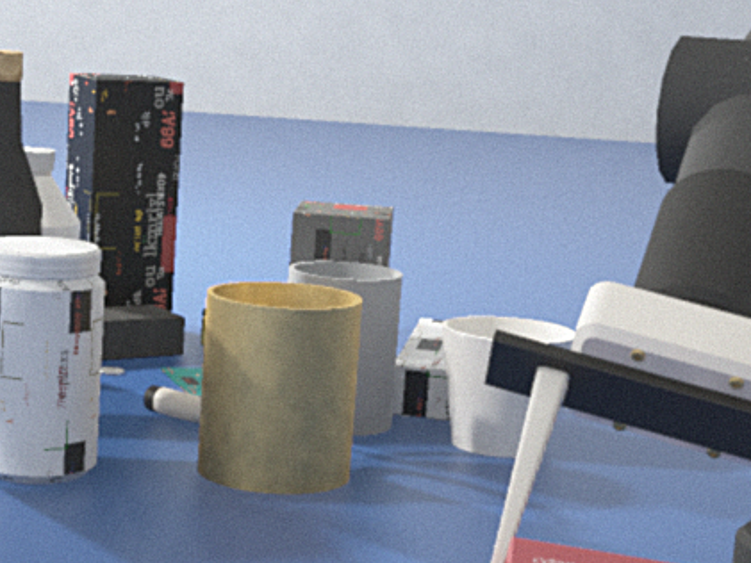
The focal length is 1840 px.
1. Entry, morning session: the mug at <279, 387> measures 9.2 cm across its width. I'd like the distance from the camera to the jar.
105.8 cm
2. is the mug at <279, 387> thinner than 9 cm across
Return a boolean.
False
